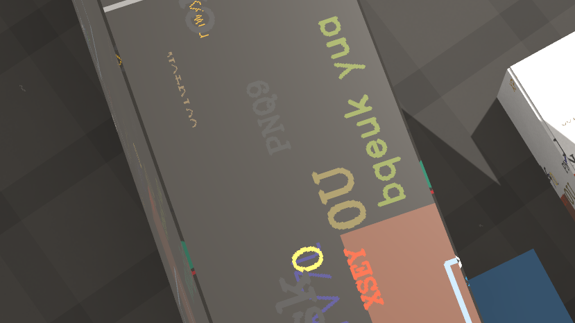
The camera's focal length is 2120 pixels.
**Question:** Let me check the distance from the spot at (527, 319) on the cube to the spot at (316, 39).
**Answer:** 0.144 metres

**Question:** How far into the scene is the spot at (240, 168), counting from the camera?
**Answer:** 0.522 metres

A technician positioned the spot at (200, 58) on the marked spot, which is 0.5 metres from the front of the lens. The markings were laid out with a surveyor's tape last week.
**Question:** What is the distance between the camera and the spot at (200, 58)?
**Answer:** 0.5 metres

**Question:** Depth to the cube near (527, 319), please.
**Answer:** 0.599 metres

